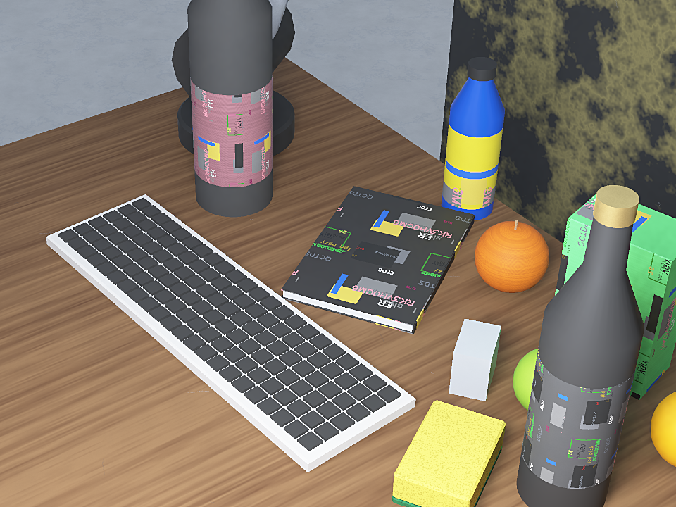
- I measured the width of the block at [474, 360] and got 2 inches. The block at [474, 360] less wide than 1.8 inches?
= Nope.
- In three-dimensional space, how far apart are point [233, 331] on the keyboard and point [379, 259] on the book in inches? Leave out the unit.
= 10.1
